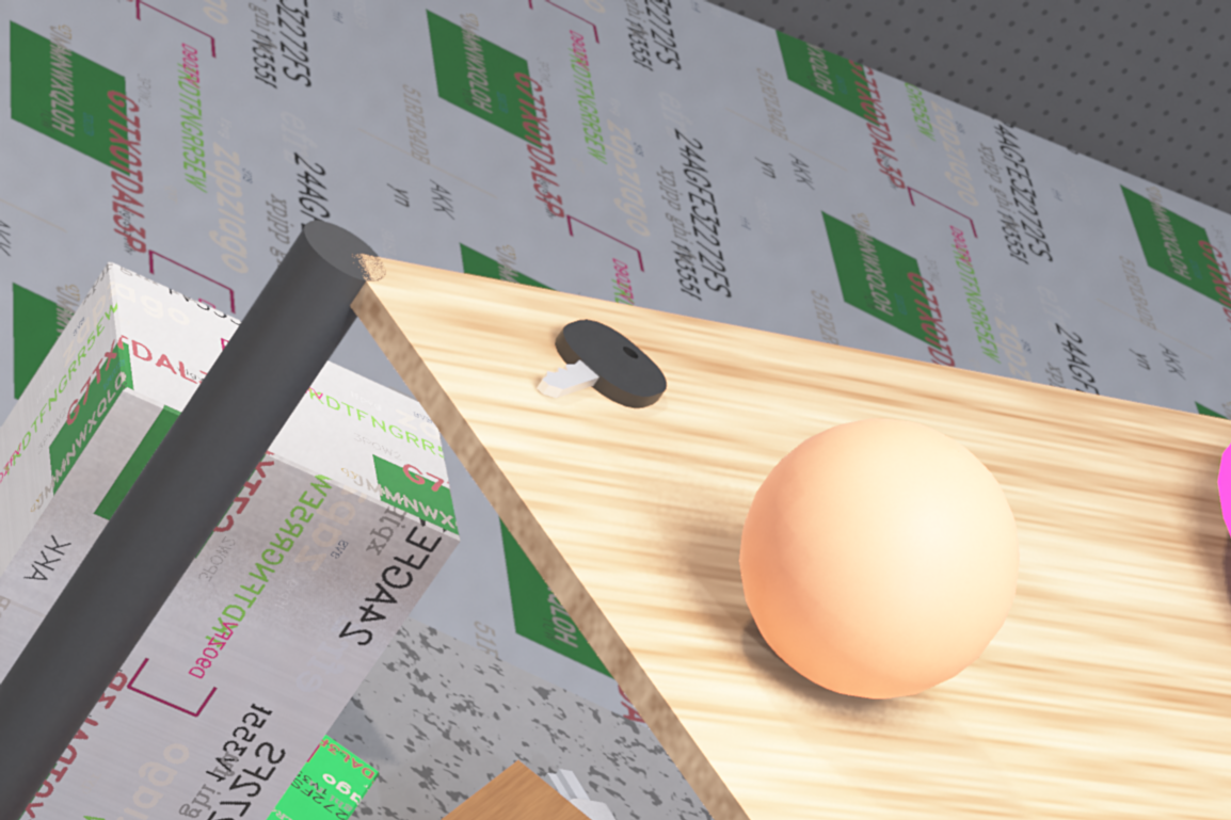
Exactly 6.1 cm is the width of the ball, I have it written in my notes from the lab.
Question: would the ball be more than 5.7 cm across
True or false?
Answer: True.

